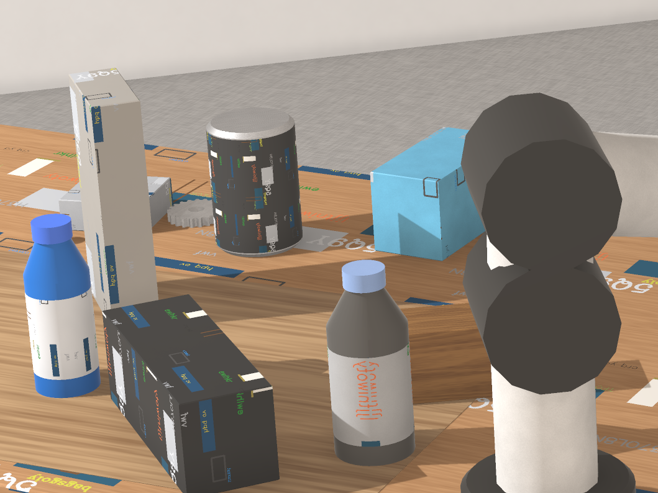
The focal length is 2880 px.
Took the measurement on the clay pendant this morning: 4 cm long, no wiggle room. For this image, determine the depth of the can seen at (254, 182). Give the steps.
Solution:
Physical size: about 12.5 cm
Edges: (249, 108), (259, 256)
Size in the image = sqrt((259 - 249)^2 + (256 - 108)^2) = 148 px
Distance from the camera = focal length * physical size / size in the image = 2880 * 12.5 / 148 = 243.2 cm
